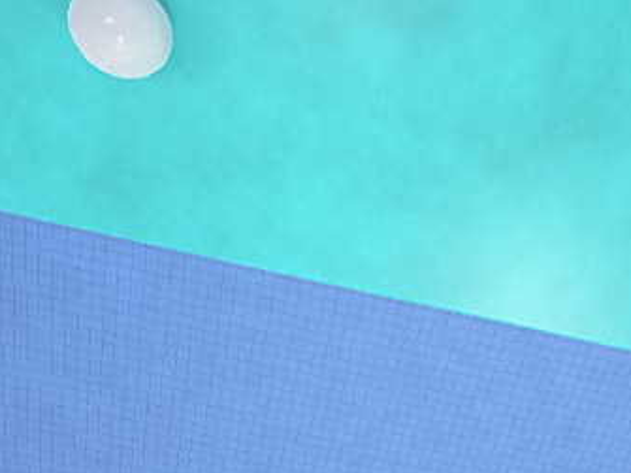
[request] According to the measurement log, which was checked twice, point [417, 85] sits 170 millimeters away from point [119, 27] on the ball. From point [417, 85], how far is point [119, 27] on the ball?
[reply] No need to estimate: it's 170 millimeters.
